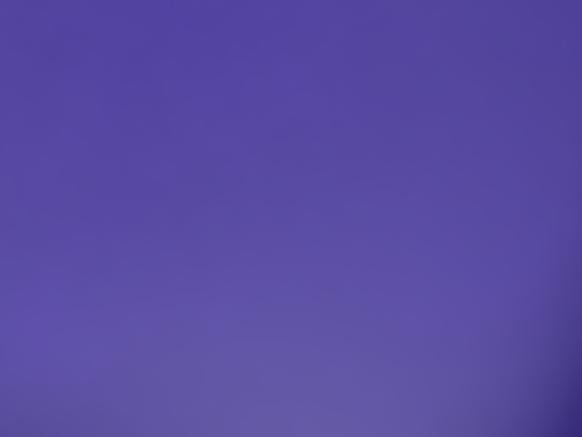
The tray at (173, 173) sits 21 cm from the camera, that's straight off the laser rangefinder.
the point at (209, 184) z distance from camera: 21.2 cm
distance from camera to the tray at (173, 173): 21 cm
